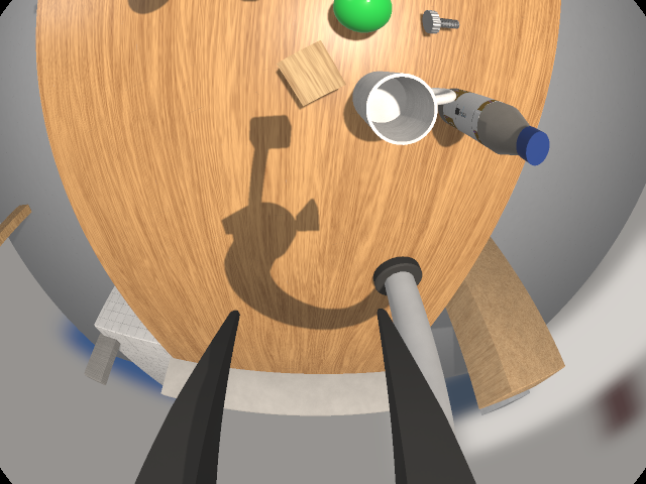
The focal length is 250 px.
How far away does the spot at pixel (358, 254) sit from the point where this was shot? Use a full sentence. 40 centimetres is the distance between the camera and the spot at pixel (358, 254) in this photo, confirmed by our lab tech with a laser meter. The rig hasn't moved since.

Measured from the camera, the spot at pixel (358, 254) is 40 centimetres away.

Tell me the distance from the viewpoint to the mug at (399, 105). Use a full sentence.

The depth of the mug at (399, 105) is 24.5 centimetres.

